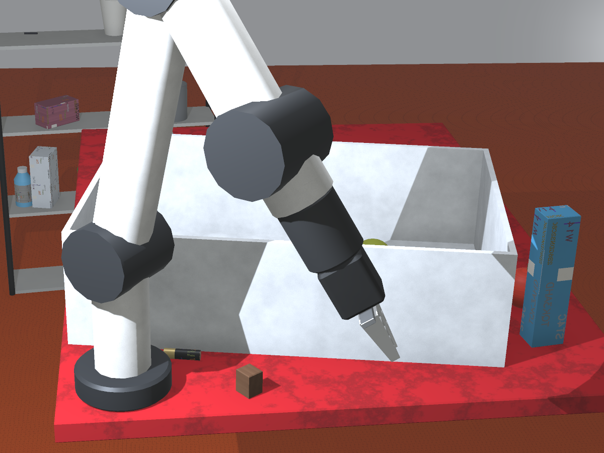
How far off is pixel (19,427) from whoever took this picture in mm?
3028 millimetres.
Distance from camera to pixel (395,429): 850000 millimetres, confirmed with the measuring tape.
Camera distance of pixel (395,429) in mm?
I think there's been a mix-up: it looks like 3075 millimetres, not 850000 millimetres.
